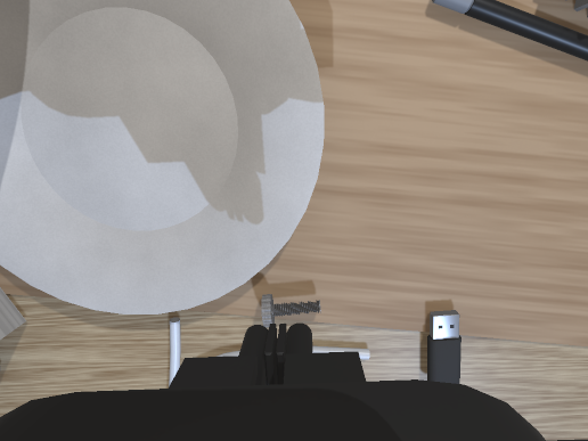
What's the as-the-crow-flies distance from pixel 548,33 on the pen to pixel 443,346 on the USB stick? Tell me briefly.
Estimated: 13.4 cm.
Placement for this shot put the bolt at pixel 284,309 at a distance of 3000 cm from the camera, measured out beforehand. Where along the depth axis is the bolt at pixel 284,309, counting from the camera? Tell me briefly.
That 3000 cm doesn't fit this picture. I'd estimate 16.5 cm.
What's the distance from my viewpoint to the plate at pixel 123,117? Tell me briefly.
Depth: 15 cm.
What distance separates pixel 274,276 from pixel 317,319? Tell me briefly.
~3 cm
